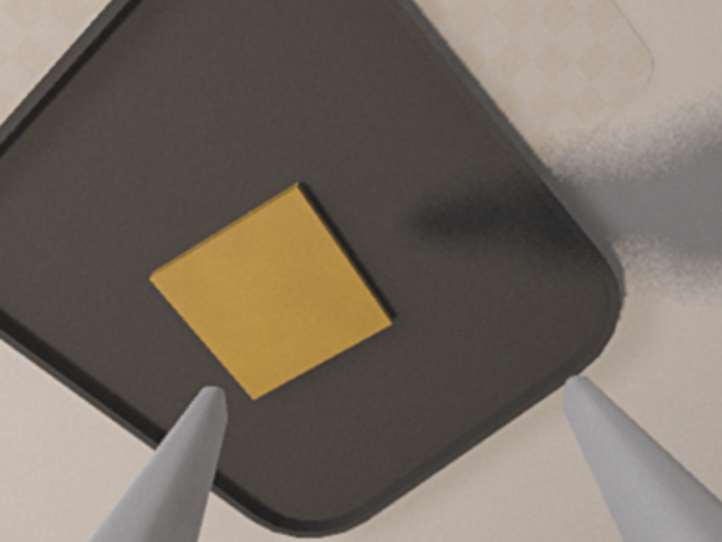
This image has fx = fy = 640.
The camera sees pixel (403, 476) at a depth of 33.1 cm.
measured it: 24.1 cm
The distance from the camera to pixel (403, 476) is 24.1 cm.
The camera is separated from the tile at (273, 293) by 20 cm.
